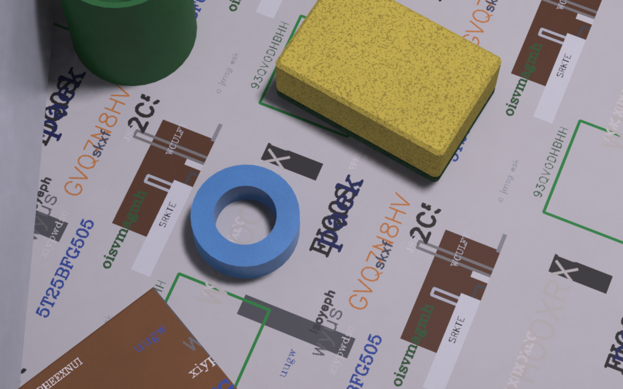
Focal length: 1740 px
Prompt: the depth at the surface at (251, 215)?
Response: 35.4 inches

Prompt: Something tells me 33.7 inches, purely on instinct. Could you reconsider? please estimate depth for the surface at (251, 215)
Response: 35.4 inches

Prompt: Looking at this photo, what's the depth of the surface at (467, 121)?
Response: 35.1 inches

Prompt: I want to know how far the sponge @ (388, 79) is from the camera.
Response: 34.9 inches

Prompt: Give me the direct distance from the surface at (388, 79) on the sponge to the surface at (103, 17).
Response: 5.8 inches

